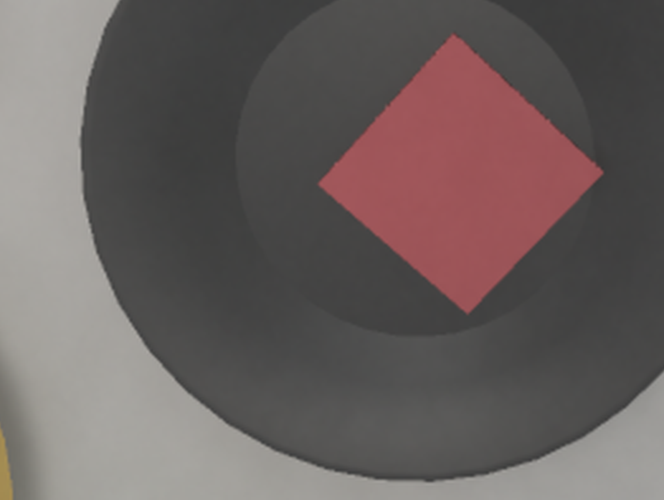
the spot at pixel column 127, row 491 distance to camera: 45.5cm
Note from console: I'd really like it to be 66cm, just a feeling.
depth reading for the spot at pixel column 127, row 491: 45.5cm
